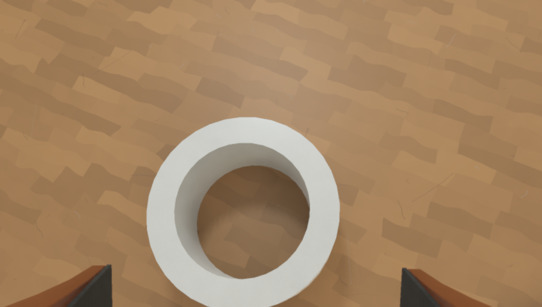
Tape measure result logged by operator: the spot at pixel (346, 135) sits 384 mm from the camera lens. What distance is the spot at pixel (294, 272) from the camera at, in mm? 292
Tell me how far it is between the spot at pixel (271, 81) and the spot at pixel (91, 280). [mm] 288
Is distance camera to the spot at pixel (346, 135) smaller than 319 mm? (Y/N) N
